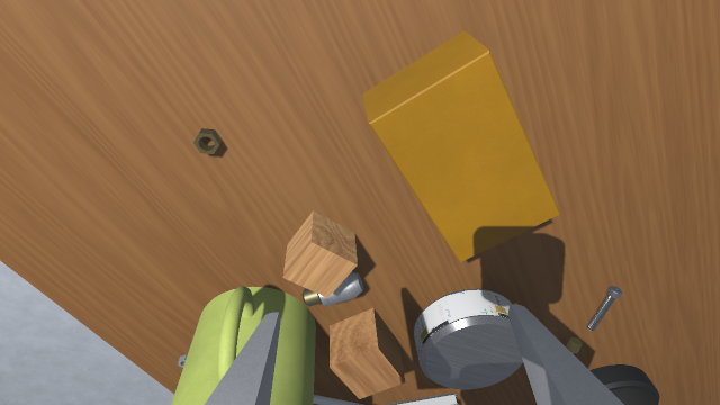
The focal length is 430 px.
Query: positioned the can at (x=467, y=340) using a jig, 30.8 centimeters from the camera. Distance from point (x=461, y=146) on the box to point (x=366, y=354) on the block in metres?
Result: 0.17
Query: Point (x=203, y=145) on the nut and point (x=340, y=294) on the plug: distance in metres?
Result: 0.133
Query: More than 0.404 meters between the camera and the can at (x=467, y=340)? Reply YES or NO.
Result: NO
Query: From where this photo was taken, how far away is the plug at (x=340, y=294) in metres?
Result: 0.297
